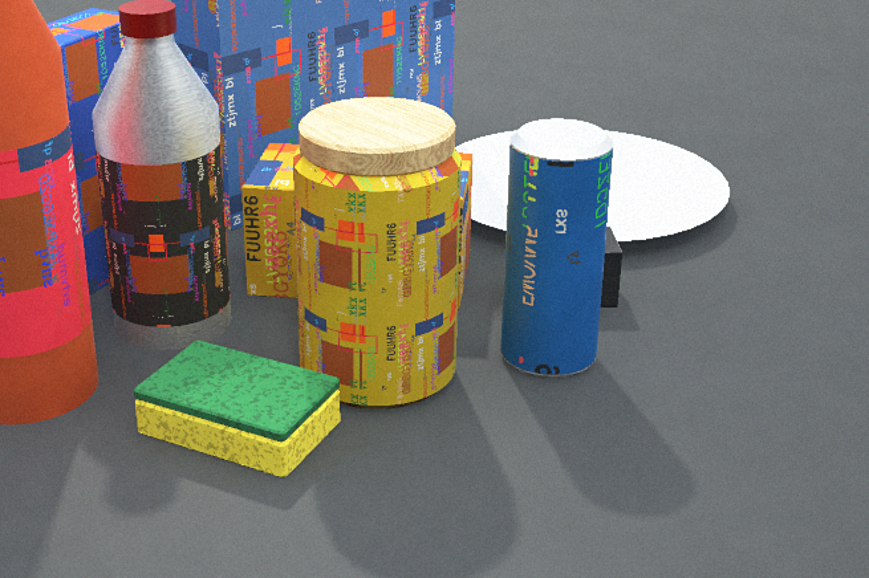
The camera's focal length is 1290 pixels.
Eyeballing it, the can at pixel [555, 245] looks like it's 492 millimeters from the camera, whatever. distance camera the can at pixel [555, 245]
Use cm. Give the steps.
True size ≈ 13.9 cm
Edge pixels: (549, 378), (562, 120)
Size in the image = √((562 - 549)² + (378 - 120)²) = 258 px
Depth = focal length · true size / size in the image = 1290 · 13.9 / 258 = 69.5 cm
